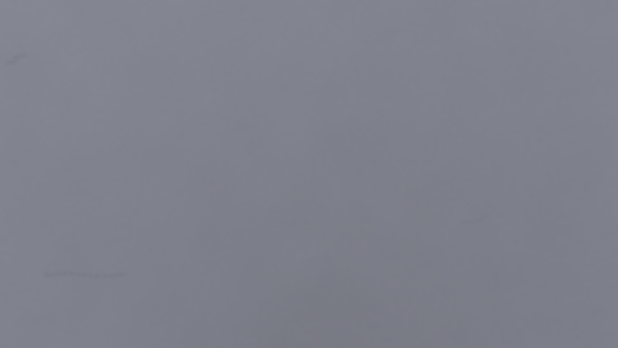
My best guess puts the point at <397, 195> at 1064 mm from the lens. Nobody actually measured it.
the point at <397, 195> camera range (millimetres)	121
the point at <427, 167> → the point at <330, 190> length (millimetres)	12
